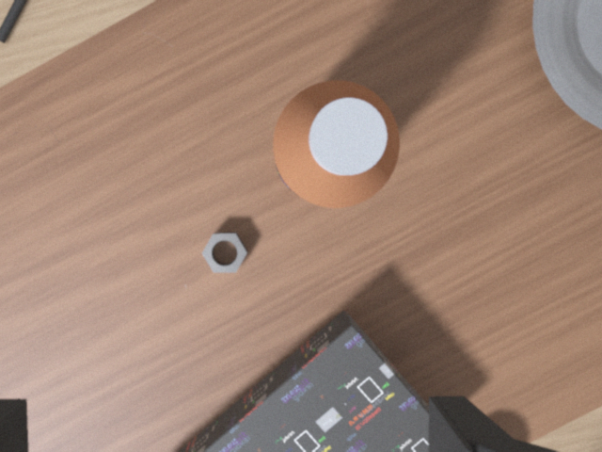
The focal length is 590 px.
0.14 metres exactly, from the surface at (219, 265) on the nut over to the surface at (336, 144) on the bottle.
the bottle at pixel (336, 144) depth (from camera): 0.184 metres
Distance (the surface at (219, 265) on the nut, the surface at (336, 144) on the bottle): 0.14 metres
